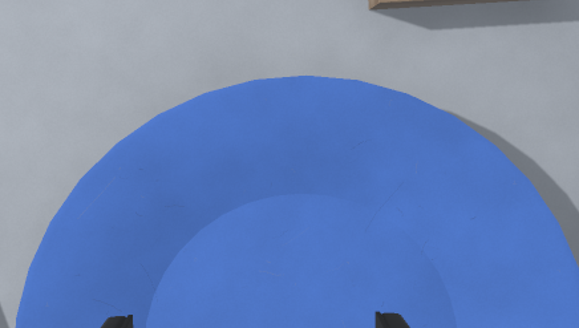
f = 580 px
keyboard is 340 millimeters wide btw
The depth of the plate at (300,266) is 263 millimeters.
